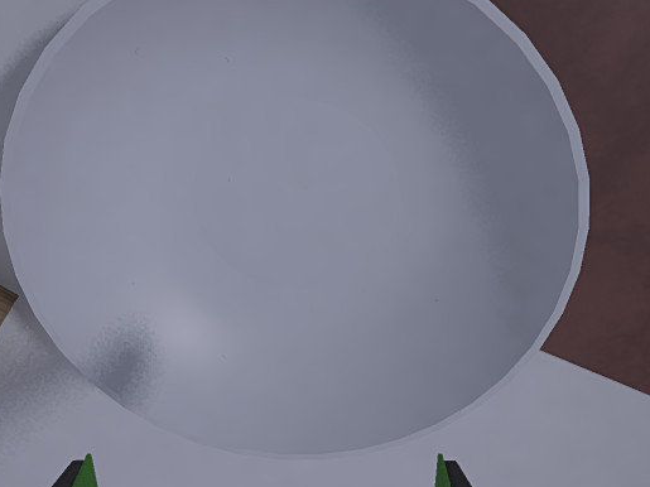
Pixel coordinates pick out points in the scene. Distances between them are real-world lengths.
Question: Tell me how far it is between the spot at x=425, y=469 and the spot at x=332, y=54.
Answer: 202 mm.

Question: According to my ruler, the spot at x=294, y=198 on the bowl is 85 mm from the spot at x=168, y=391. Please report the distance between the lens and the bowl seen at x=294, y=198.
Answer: 229 mm.

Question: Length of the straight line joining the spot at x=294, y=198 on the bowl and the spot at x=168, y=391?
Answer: 85 mm.

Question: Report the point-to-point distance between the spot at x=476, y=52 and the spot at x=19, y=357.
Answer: 219 mm.

